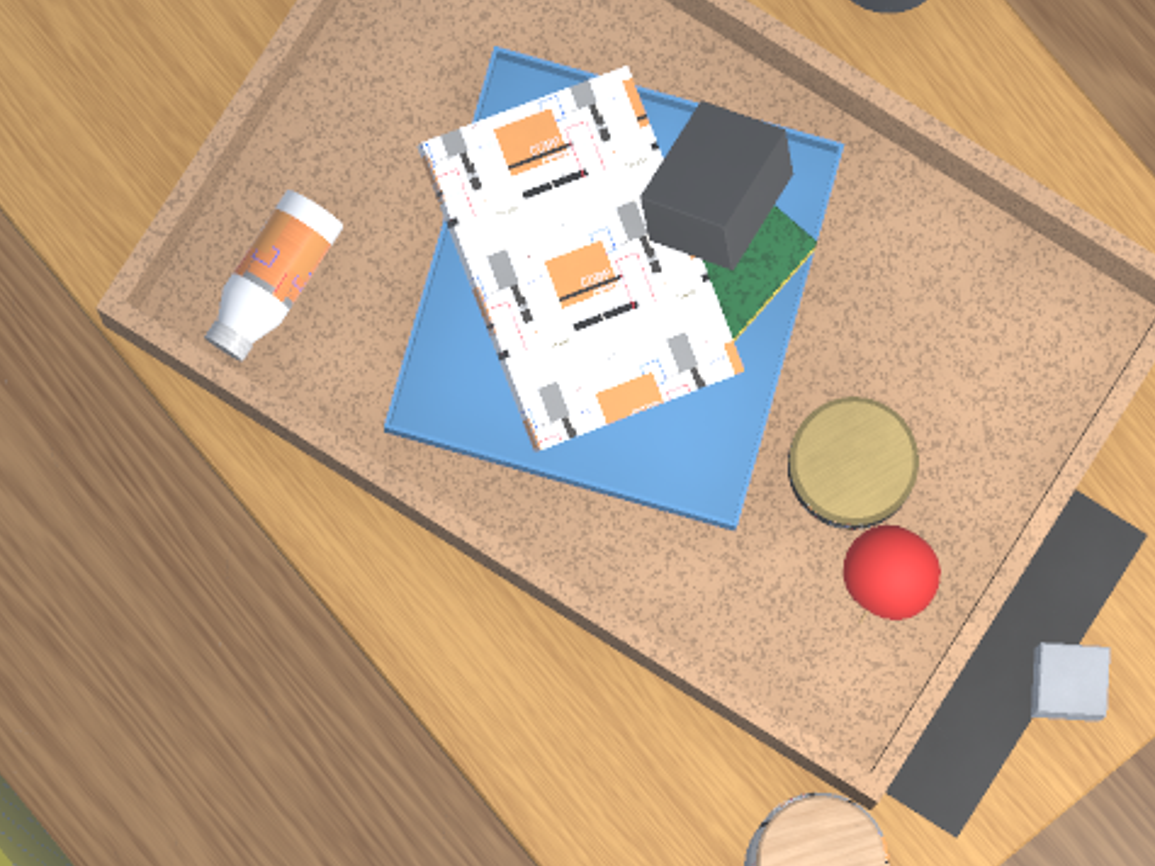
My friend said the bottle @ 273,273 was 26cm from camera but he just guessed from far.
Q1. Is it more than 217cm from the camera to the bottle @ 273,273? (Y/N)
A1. Y

